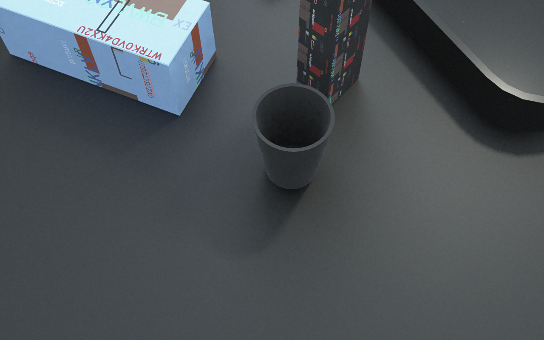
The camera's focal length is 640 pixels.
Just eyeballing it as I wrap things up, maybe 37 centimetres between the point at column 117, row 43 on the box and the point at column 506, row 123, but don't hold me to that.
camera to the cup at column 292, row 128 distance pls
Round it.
approximately 56 centimetres
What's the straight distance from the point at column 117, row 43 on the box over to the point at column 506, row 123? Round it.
approximately 35 centimetres
